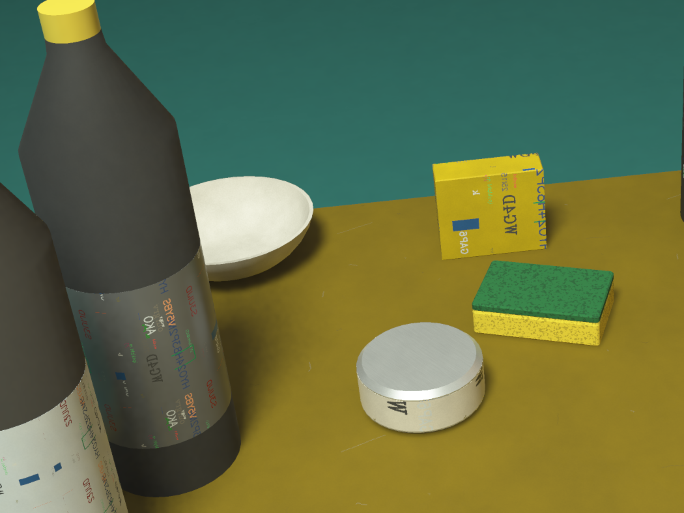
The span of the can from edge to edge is 8.3 centimeters.
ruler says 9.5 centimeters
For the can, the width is 9.5 centimeters.
